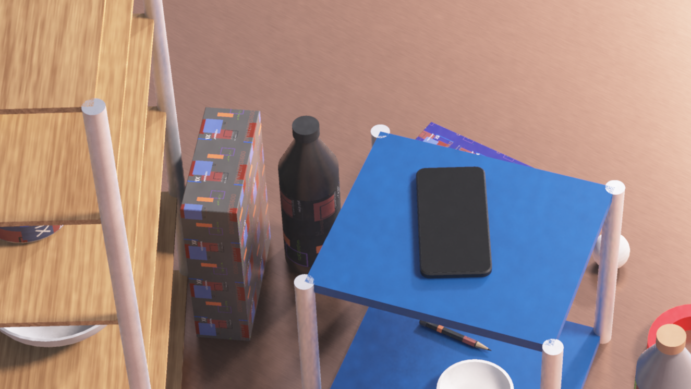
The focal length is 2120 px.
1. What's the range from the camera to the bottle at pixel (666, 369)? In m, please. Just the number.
2.15
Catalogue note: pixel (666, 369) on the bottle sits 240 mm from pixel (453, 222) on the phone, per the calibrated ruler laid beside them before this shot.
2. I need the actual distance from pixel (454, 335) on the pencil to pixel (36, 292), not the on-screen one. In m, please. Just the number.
0.55
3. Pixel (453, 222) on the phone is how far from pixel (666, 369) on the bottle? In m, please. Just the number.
0.24
